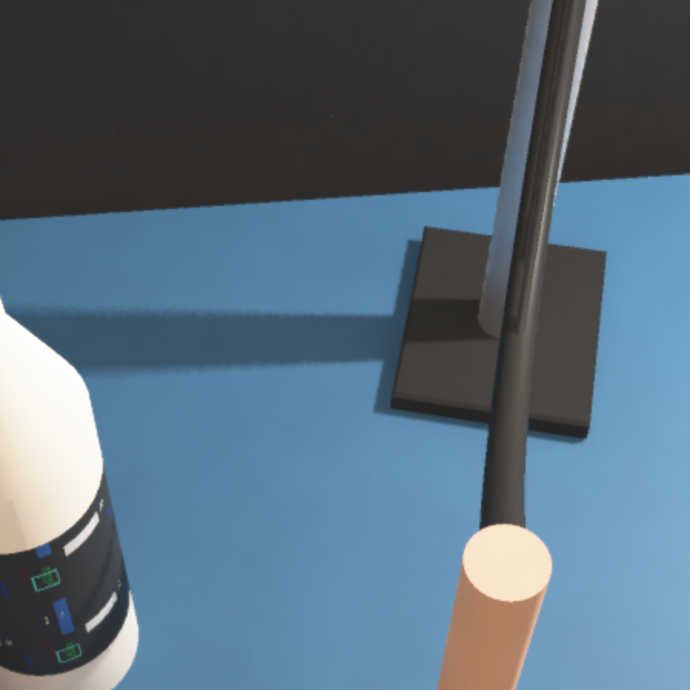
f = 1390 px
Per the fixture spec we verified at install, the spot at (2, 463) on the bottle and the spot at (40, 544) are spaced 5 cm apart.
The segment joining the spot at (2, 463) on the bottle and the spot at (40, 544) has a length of 5 cm.
